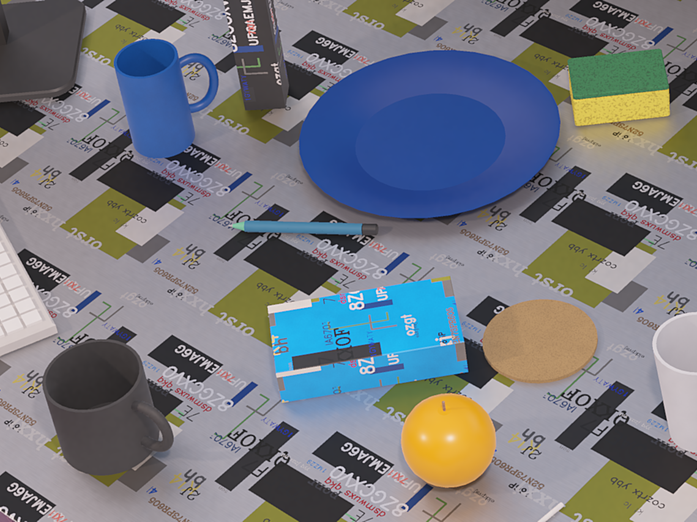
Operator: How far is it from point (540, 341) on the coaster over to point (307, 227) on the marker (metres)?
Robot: 0.28
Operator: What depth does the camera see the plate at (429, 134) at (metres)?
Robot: 2.3
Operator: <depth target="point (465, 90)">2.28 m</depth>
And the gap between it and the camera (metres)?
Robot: 2.28
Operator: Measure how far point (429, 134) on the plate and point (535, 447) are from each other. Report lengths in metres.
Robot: 0.43
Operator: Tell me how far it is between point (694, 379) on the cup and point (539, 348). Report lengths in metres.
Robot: 0.21
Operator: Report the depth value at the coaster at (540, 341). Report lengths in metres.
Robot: 2.01
